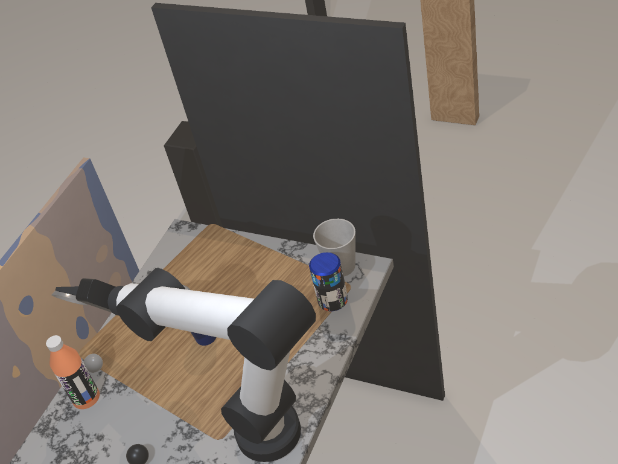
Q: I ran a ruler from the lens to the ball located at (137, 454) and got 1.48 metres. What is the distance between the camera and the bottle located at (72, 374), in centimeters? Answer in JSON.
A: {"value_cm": 154}
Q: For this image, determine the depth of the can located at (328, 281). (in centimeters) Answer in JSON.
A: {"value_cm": 161}
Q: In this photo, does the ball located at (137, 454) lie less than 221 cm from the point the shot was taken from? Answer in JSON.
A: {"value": true}
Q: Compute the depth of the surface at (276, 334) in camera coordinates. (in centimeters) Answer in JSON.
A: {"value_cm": 117}
